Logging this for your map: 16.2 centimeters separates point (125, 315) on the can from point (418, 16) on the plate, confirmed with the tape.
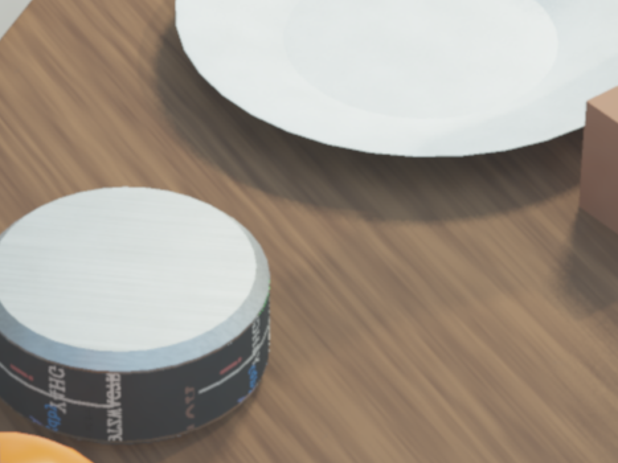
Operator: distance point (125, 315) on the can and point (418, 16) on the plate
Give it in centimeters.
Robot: 16.2 centimeters
